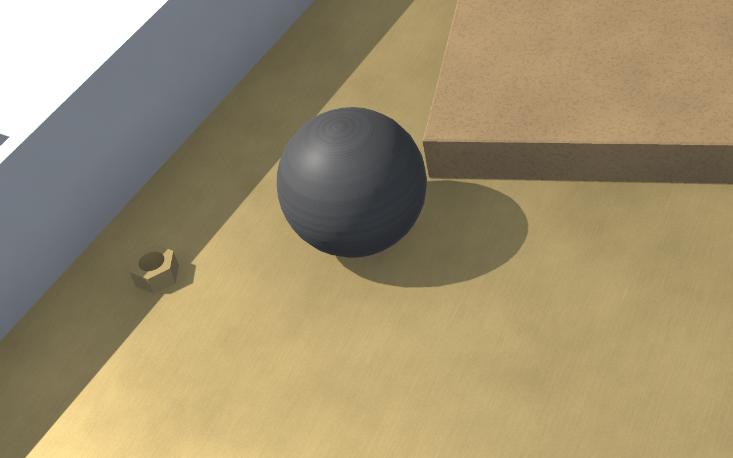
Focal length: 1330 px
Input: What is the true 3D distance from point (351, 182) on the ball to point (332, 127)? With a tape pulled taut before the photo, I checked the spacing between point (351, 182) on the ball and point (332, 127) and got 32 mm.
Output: 32 mm
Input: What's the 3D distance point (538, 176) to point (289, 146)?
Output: 142 mm
